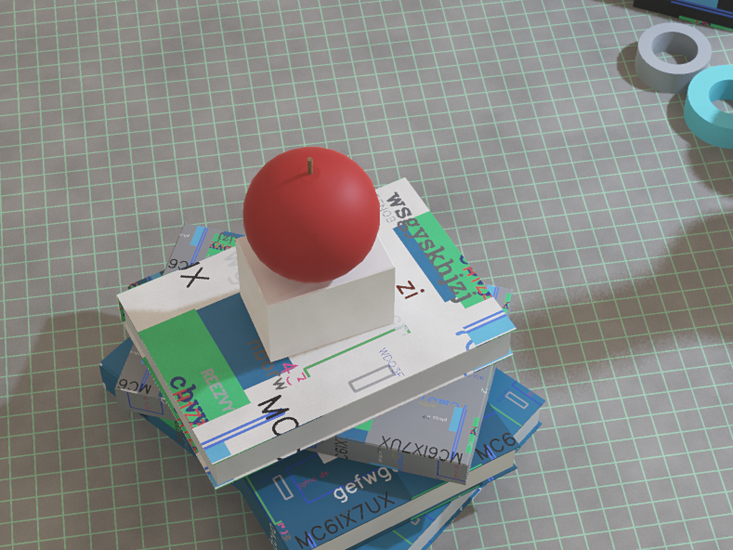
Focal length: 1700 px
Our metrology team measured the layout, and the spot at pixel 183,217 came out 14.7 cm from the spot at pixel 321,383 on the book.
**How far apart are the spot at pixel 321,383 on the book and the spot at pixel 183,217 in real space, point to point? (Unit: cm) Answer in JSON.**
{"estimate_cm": 14.7}

